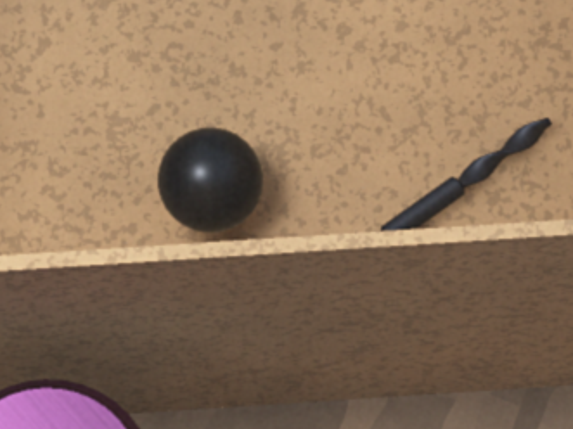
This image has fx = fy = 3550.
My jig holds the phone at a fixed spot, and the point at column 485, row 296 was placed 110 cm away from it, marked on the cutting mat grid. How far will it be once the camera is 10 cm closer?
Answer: 100 cm.
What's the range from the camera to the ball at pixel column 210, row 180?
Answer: Approximately 119.1 cm.
